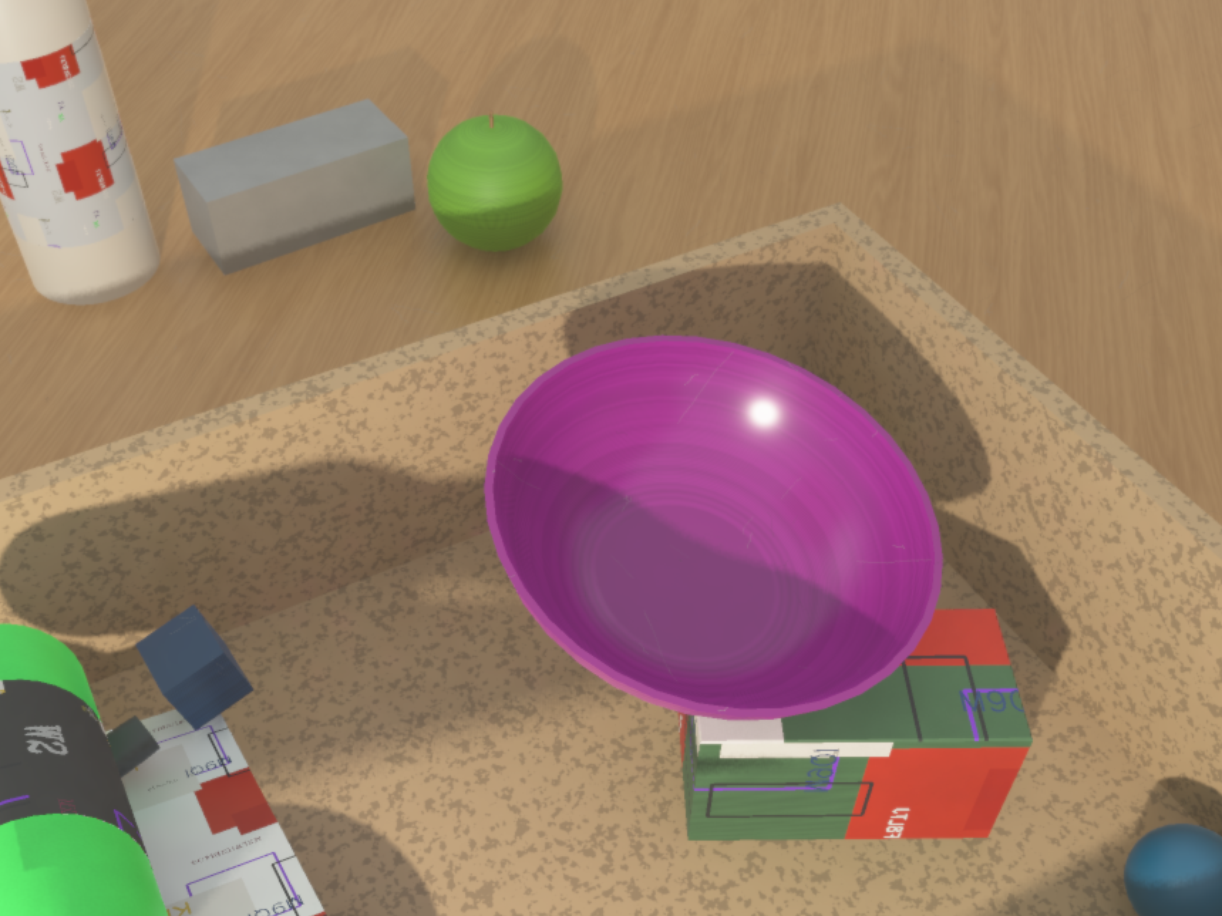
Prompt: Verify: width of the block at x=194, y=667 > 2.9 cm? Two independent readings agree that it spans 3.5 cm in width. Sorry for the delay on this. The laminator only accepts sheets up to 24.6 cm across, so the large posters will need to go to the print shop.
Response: yes

